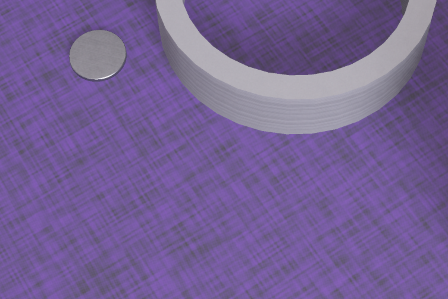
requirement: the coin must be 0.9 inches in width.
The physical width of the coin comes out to 0.8 inches.
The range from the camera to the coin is 14.7 inches.
